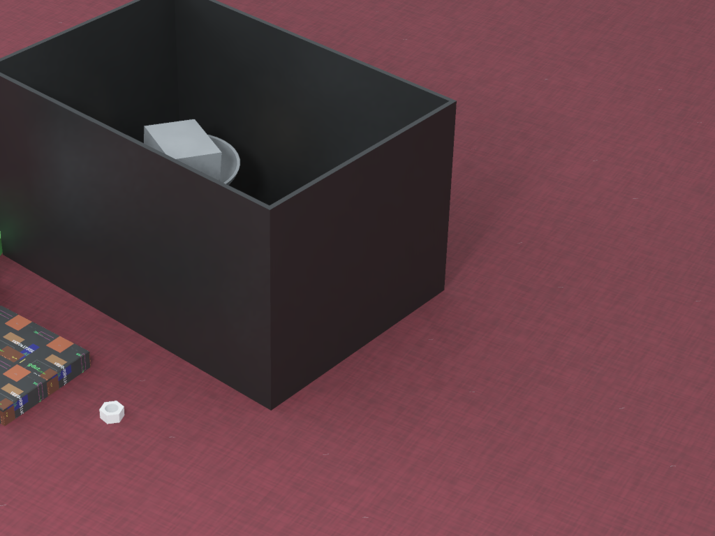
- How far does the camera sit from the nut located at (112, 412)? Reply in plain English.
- About 155cm.
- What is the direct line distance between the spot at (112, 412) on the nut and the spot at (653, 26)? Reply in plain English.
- approx 102cm
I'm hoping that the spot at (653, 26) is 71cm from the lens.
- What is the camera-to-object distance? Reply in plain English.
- Depth: 223cm.
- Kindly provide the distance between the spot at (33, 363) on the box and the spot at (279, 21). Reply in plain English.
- Around 79cm.
